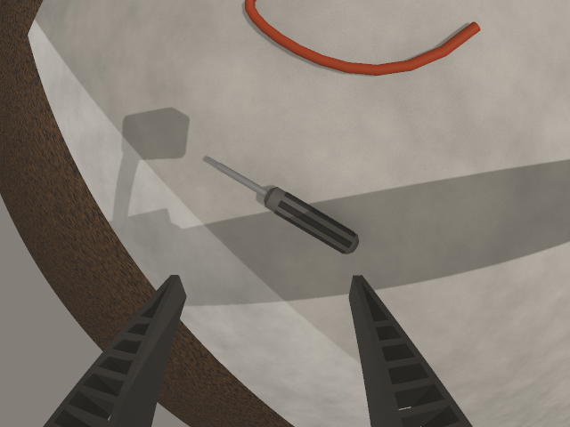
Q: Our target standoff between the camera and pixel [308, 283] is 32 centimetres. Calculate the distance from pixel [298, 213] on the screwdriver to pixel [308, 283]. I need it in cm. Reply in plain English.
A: Just about 6.9 centimetres.
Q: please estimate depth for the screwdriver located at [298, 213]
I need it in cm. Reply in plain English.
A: Depth: 16.4 centimetres.
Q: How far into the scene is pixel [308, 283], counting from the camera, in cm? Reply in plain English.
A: I'd say 20.5 centimetres.
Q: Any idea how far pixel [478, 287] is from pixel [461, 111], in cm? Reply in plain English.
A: Around 13.1 centimetres.
